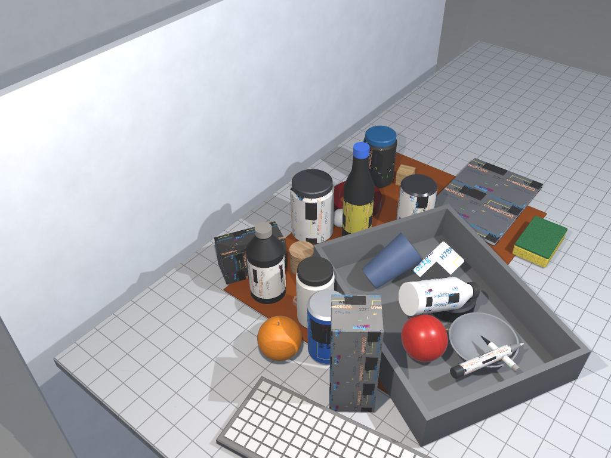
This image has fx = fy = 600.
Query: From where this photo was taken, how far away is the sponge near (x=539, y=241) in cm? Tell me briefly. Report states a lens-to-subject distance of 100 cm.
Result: The camera is 100 cm from the sponge near (x=539, y=241).
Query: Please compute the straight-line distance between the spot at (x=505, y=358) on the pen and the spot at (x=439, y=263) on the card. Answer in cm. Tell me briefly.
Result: It comes to 18.1 cm.
